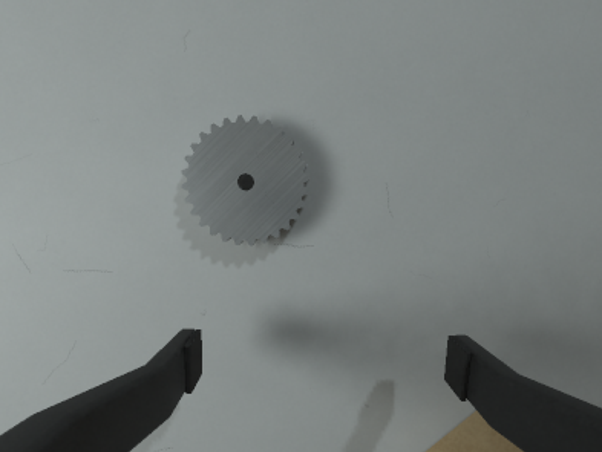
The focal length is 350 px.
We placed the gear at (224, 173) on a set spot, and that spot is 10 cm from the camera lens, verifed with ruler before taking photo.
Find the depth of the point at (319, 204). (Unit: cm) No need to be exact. 11 cm
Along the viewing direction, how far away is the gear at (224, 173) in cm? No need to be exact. 10 cm
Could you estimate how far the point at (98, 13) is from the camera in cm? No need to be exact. 10 cm
